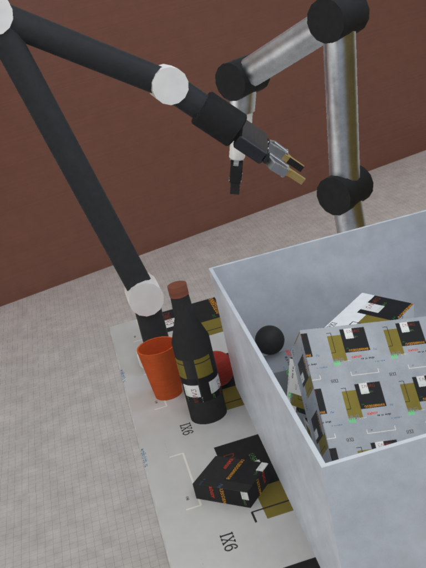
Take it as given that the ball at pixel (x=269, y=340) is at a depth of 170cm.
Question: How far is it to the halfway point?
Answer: Going by the figure you gave, it's 85cm.

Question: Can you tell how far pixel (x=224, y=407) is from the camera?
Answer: Along the camera's viewing axis, pixel (x=224, y=407) is 174.9cm out.

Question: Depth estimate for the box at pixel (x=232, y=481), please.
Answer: The distance from the camera to the box at pixel (x=232, y=481) is 146.7cm.

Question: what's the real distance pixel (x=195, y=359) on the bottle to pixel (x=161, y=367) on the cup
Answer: The distance from pixel (x=195, y=359) on the bottle to pixel (x=161, y=367) on the cup is 16.7cm.

